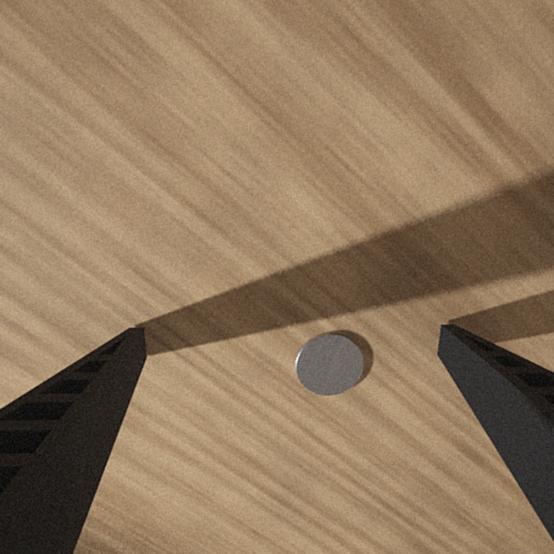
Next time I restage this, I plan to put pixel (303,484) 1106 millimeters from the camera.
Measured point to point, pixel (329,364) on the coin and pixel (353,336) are 13 millimeters apart.
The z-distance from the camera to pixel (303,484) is 181 millimeters.
